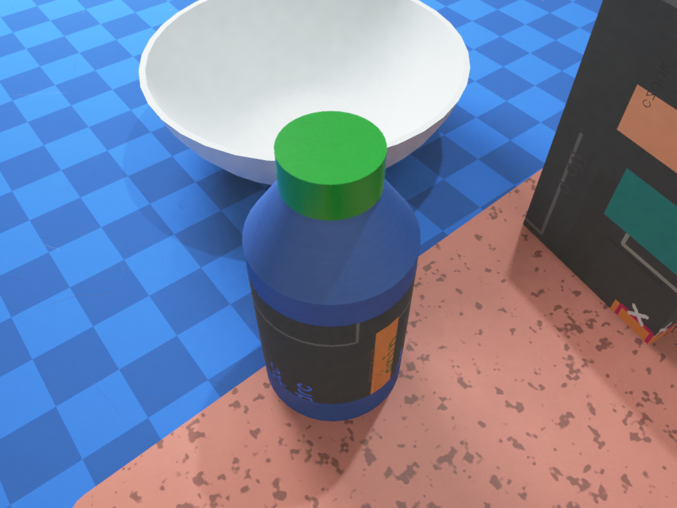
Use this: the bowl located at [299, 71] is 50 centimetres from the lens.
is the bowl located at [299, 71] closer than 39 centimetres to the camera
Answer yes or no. No.
